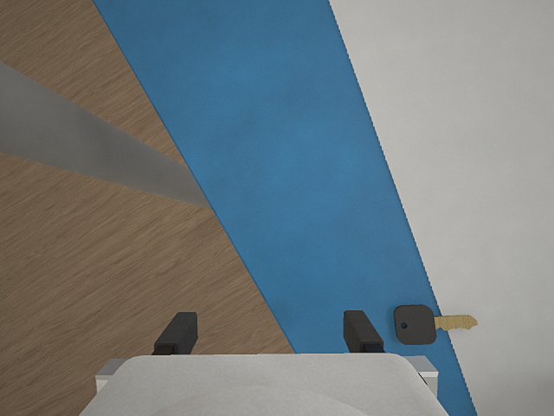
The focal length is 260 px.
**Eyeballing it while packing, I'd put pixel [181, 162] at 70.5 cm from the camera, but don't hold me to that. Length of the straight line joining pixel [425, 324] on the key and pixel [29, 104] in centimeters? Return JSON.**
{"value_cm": 40.6}

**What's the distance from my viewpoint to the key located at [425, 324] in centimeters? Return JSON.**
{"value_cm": 16.4}

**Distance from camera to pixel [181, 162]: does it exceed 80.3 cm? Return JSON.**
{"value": true}

